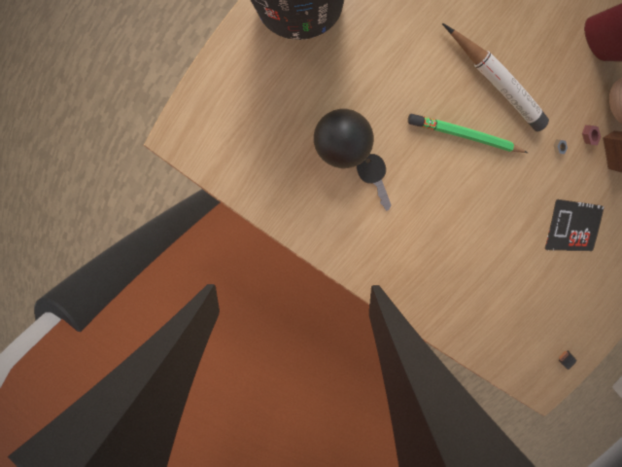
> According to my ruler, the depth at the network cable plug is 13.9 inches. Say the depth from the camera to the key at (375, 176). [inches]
Around 9.5 inches.
